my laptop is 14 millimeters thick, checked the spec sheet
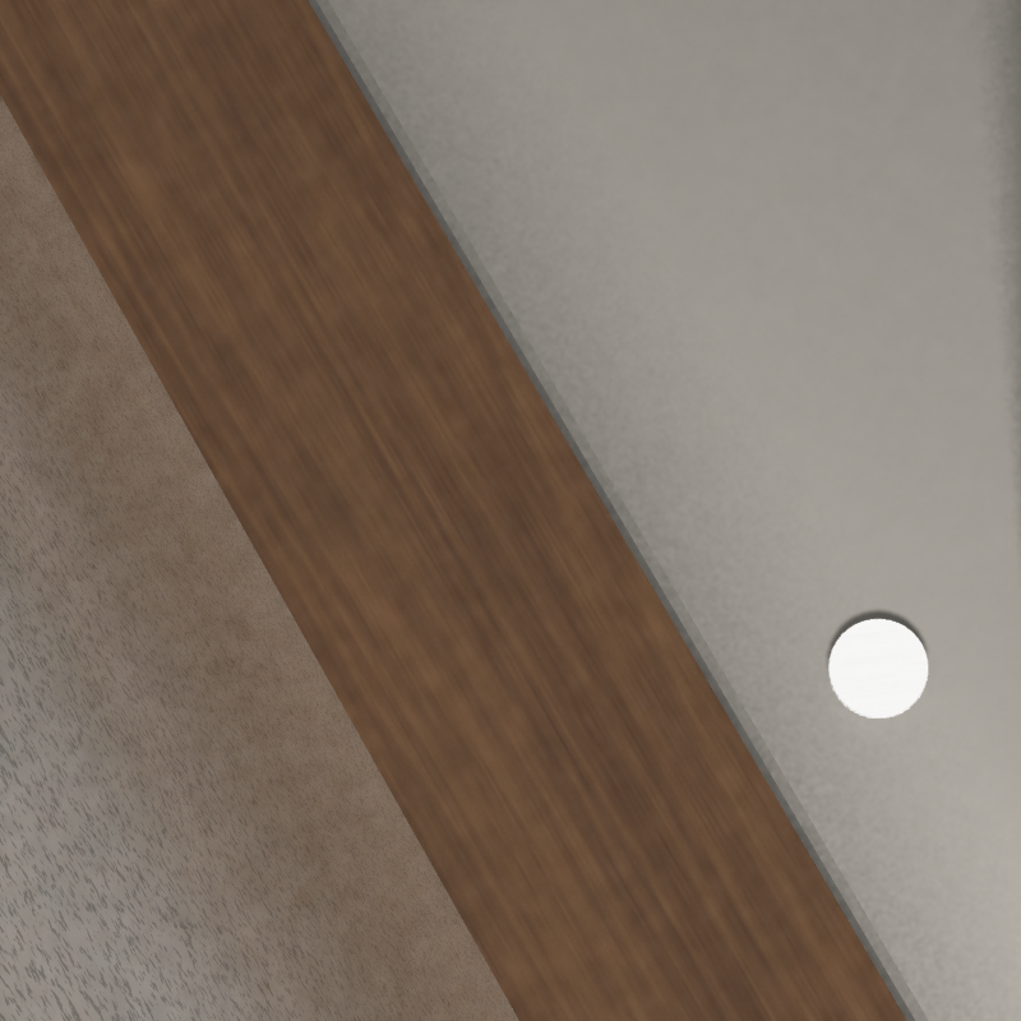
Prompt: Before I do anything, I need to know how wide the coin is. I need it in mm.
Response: 19 millimeters

